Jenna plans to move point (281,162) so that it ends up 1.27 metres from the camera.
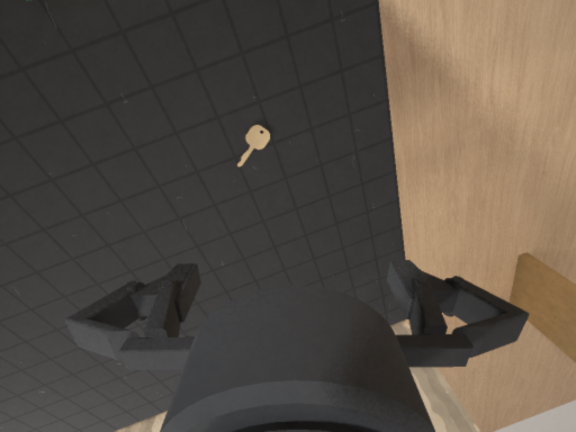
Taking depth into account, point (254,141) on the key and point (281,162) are 0.04 metres apart.
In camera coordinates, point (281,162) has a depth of 0.33 metres.
